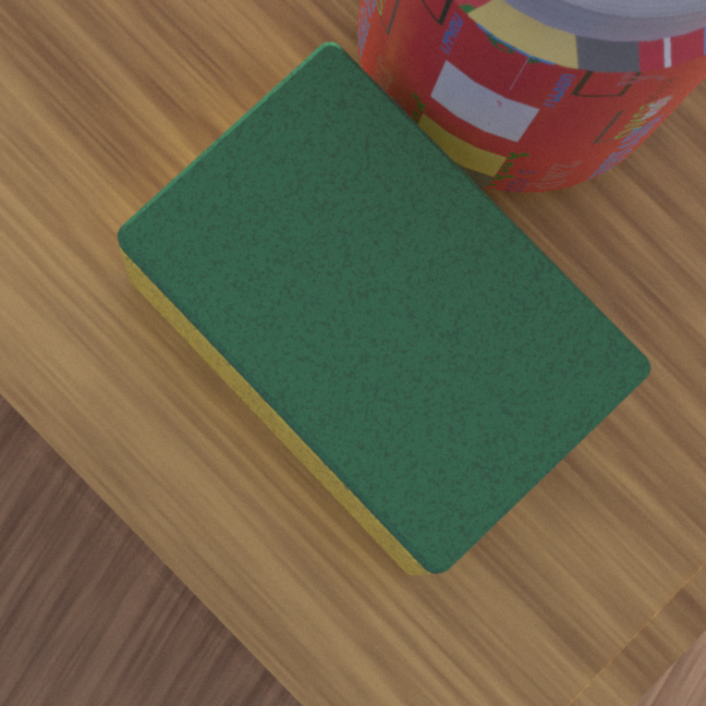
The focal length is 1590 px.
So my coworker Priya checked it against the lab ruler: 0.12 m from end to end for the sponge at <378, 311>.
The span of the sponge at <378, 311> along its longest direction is 0.12 m.
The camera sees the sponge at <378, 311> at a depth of 0.407 m.
